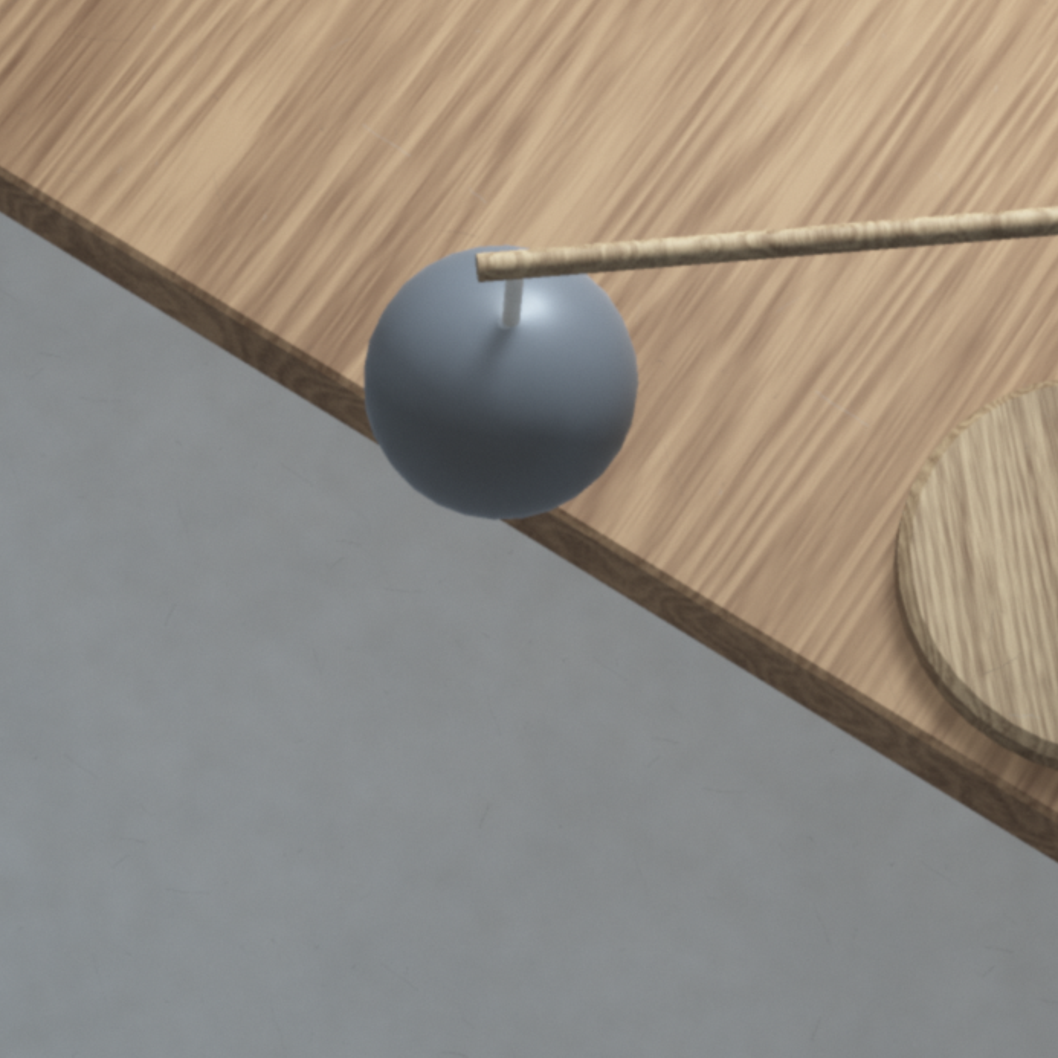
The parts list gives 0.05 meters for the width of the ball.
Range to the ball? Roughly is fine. 0.59 meters.
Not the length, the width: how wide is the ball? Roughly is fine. 0.05 meters.
